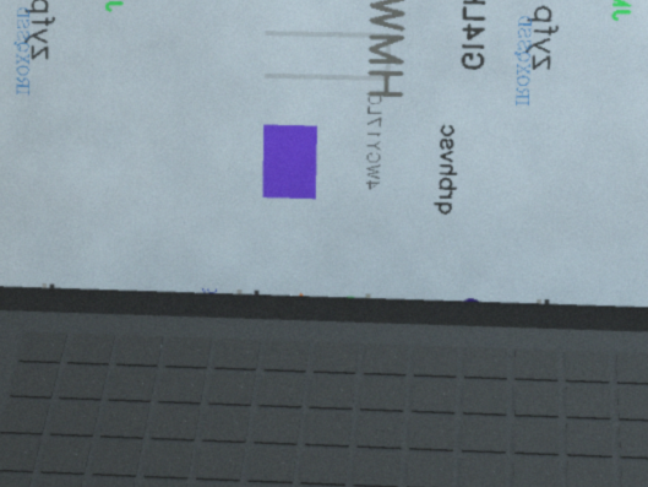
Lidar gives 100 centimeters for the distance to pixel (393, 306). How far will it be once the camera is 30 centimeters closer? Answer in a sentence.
It works out to 70 centimeters.

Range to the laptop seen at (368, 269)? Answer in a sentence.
Seen from the camera, the laptop seen at (368, 269) lies at a depth of 99.8 centimeters.

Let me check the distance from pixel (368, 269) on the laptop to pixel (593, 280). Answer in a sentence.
Pixel (368, 269) on the laptop and pixel (593, 280) are 10.9 centimeters apart.

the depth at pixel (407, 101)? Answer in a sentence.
The camera depth at pixel (407, 101) is 98.7 centimeters.

